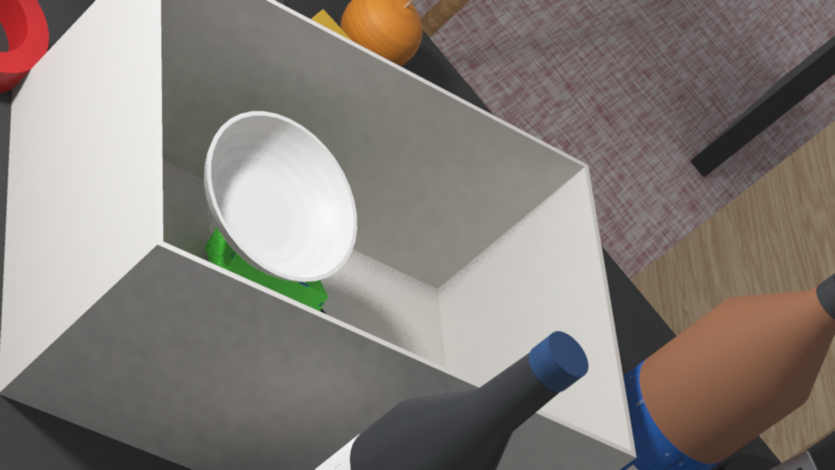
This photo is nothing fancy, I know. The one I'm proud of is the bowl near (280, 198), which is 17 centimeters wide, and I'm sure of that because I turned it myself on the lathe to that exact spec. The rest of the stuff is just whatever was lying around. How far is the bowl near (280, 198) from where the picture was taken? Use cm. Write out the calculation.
Actual size ≈ 17.0 cm (given)
Endpoints: (215, 134), (344, 263)
Size in pixels = √((344 − 215)² + (263 − 134)²) = 182 px
Focal length ≈ 2420 px
Depth = focal length × actual size / size in pixels = 2420 × 17.0 / 182 = 226.0 cm
